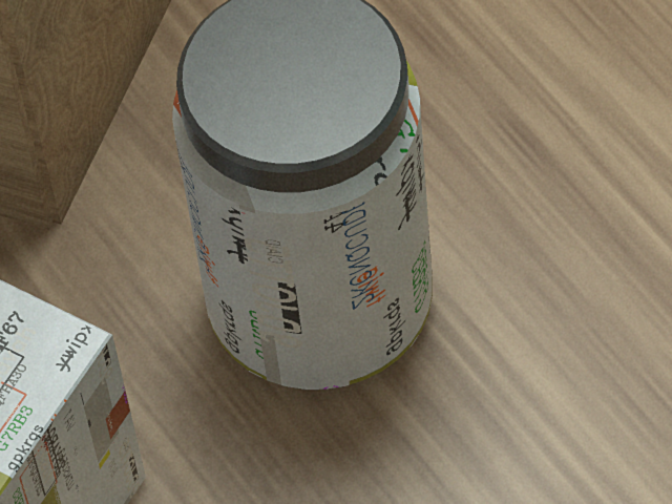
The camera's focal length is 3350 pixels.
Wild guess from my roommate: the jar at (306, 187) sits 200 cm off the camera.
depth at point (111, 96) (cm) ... 115.4
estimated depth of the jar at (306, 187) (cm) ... 99.6
